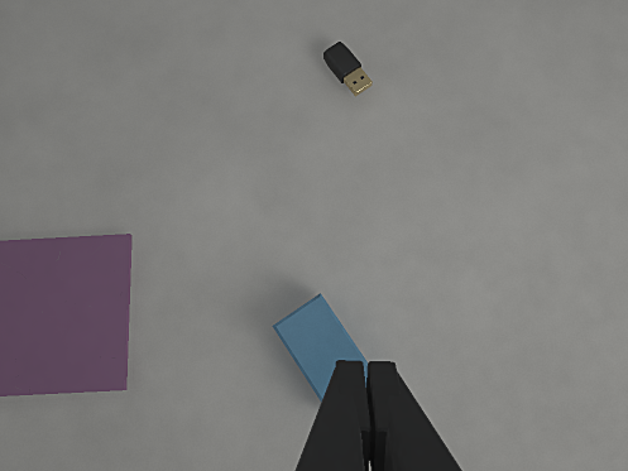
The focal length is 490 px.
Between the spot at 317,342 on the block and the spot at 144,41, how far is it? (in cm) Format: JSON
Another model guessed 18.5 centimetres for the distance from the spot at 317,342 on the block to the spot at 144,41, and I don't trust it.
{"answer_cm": 20.8}
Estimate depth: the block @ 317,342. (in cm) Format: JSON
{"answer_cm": 23.5}
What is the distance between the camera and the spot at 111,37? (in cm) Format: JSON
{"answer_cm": 29.2}
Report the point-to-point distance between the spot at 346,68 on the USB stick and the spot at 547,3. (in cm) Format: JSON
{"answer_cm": 13.3}
